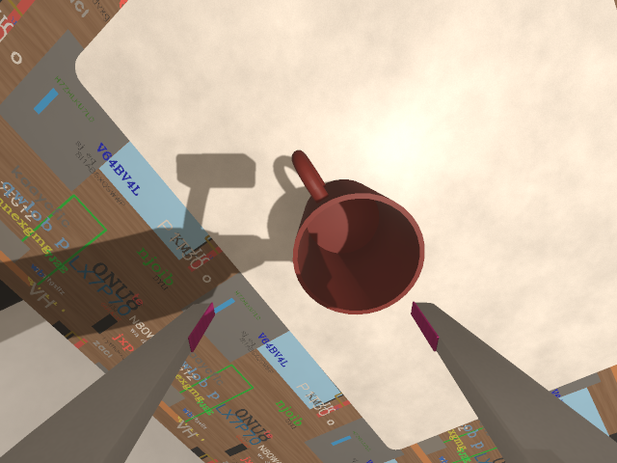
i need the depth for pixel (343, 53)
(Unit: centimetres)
20 cm.

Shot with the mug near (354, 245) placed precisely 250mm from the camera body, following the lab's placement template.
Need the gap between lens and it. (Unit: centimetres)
25 cm.

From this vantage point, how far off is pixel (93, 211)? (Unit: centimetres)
25.7 cm.

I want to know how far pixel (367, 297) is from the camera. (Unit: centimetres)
16.8 cm.

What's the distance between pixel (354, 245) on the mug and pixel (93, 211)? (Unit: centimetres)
28.8 cm.

